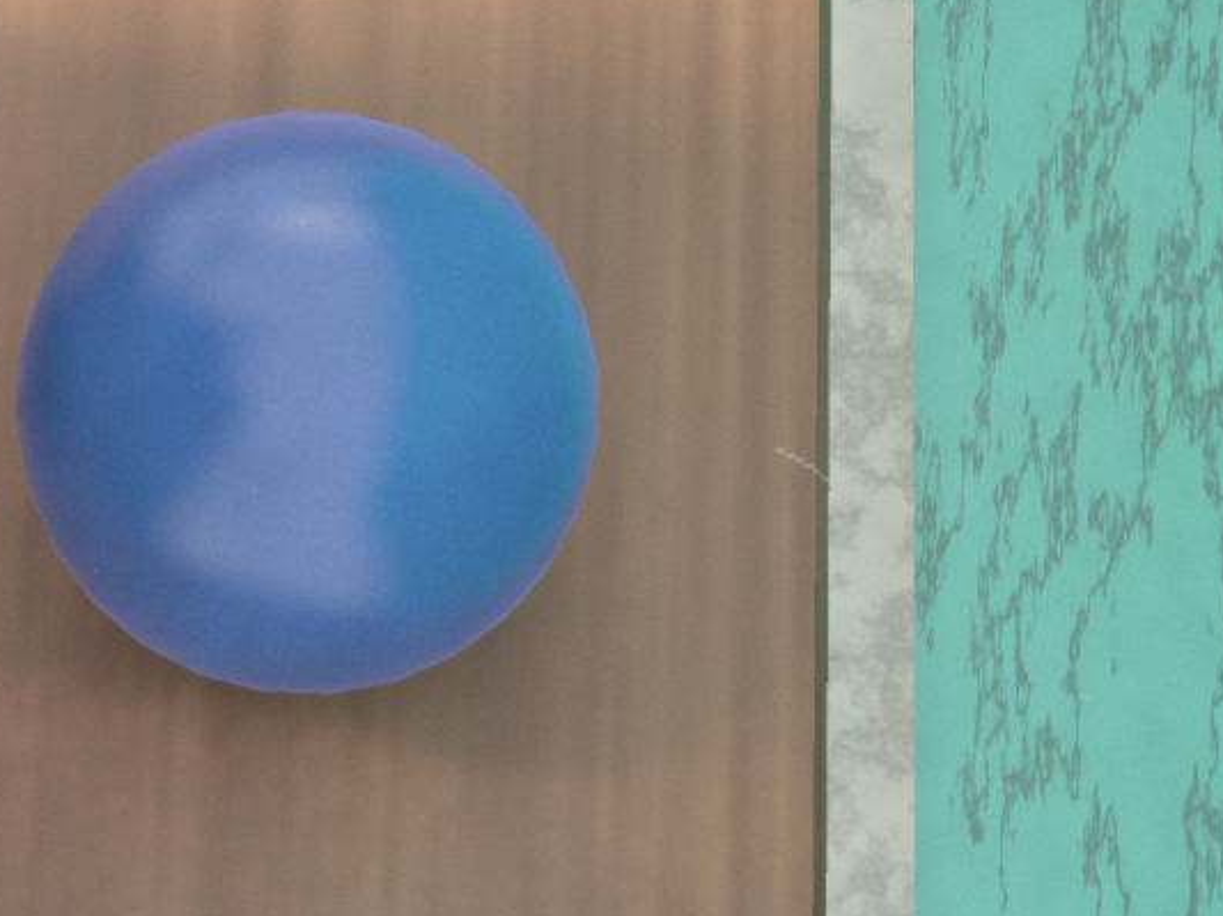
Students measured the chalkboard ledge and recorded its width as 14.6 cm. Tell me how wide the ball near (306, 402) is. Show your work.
Distance ≈ 37.8 cm
Edges: (17, 402), (597, 402)
Span in pixels = 597 − 17 = 580 px
Focal length ≈ 3400 px
True span = distance × span in pixels ÷ focal length = 37.8 × 580 ÷ 3400 = 6.4 cm
